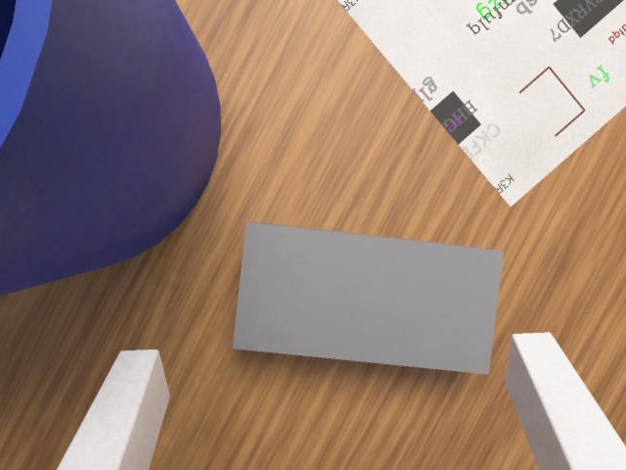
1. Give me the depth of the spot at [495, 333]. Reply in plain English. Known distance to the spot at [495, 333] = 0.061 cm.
0.061 cm can't be right. It looks like about 16.7 cm.
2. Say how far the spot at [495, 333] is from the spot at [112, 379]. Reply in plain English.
roughly 11.2 cm
